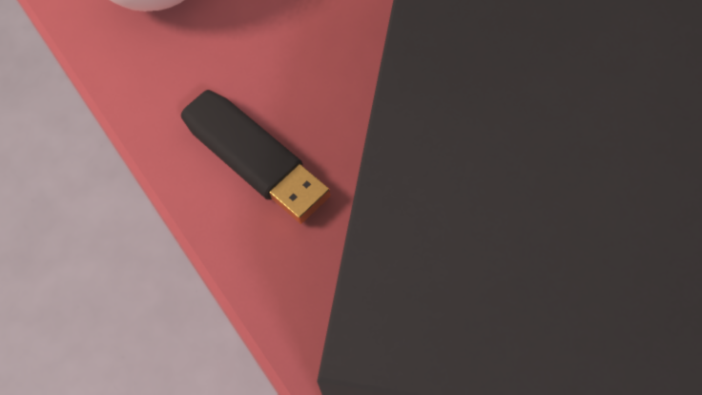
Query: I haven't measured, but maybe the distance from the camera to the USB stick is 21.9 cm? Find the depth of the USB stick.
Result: approximately 24.8 cm
